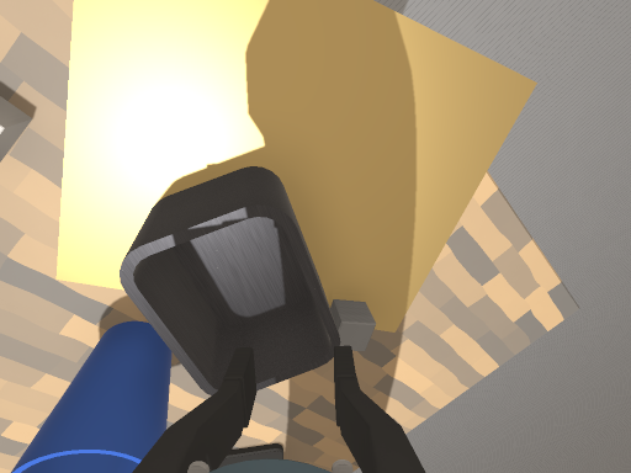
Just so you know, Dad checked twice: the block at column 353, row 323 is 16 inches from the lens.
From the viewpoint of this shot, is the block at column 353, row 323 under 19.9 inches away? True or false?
True.

